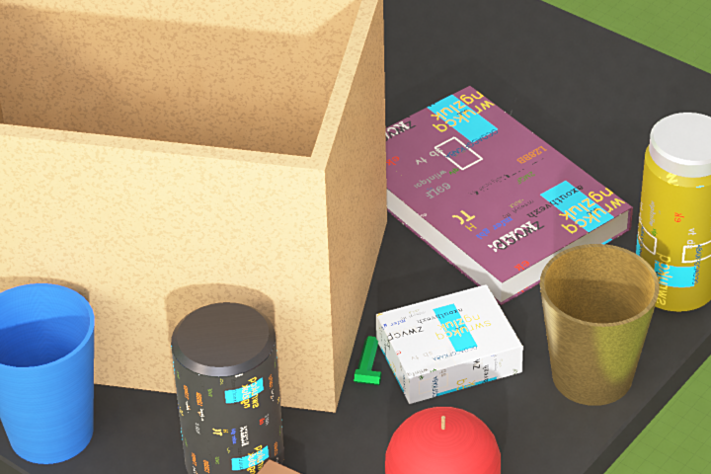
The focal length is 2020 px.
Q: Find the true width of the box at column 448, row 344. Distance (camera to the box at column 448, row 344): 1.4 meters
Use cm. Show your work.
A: Distance: about 140.0 cm (from the question)
Endpoints: (387, 360), (509, 325)
Span in pixels = sqrt((509 - 387)^2 + (360 - 325)^2) = 127 px
True span = distance * span in pixels / focal length = 140.0 * 127 / 2020 = 8.8 cm
